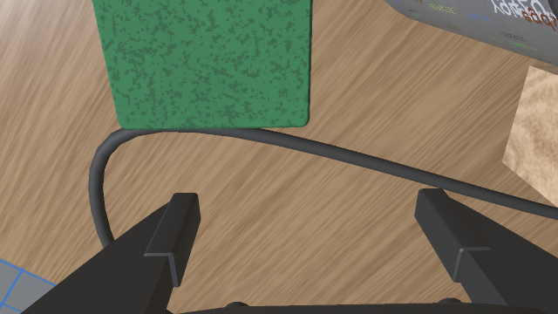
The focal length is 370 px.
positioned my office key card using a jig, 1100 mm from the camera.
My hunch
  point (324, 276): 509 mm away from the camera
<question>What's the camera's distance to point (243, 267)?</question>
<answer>208 mm</answer>
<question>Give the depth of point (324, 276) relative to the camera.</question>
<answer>212 mm</answer>
